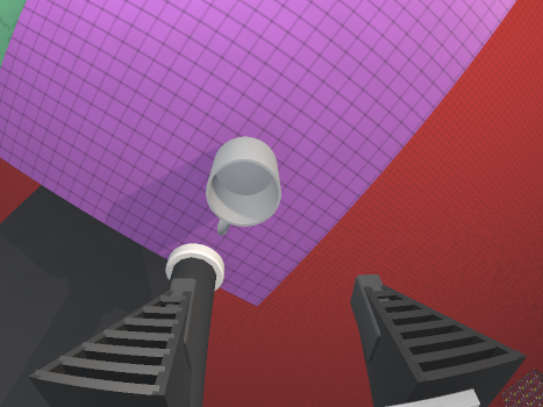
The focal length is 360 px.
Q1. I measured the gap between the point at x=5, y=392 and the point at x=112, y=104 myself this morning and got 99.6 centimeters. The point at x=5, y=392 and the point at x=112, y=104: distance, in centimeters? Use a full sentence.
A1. The direct distance between the point at x=5, y=392 and the point at x=112, y=104 works out to 99.6 centimeters.

